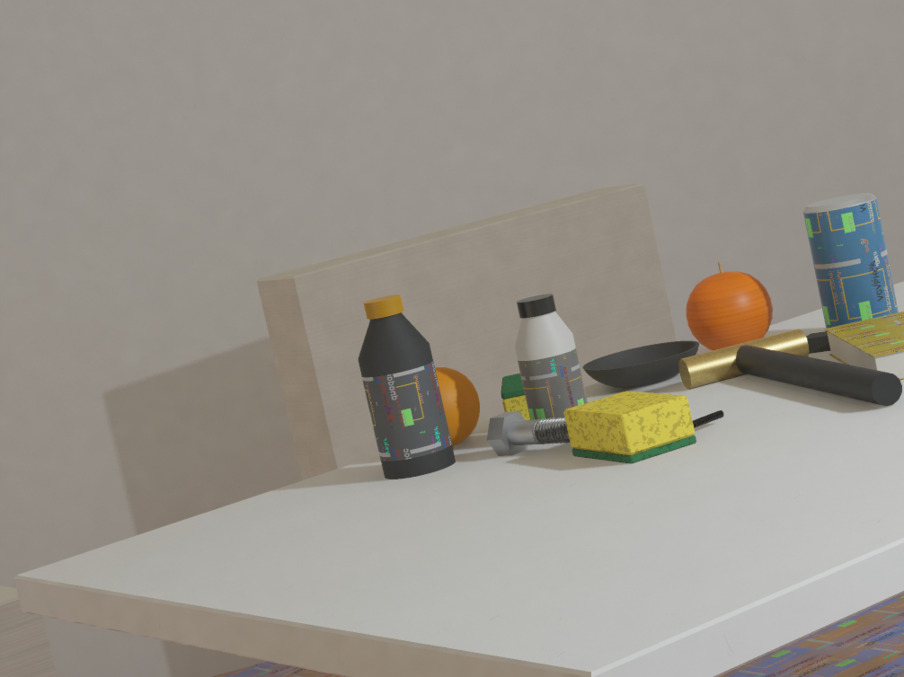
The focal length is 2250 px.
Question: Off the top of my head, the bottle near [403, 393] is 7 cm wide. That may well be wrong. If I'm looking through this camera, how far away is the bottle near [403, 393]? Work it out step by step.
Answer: True size ~ 5.7 cm
Edges: (366, 394), (437, 378)
Size in pixels = sqrt((437 - 366)**2 + (394 - 378)**2) = 73 px
Depth = focal length * true size / size in pixels = 2250 * 5.7 / 73 = 175.7 cm
